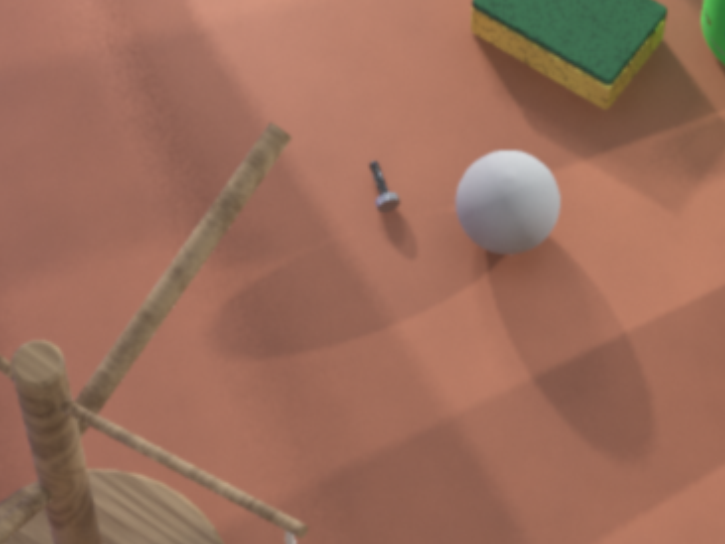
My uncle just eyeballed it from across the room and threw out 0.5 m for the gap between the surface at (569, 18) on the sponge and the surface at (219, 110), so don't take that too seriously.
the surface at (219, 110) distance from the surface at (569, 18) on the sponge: 0.2 m
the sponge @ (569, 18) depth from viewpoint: 1.7 m
